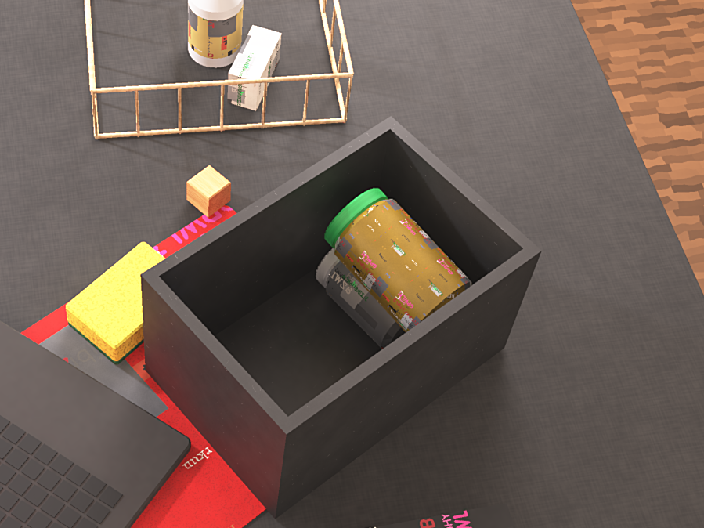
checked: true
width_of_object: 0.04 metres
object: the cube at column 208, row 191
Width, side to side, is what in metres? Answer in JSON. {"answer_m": 0.04}
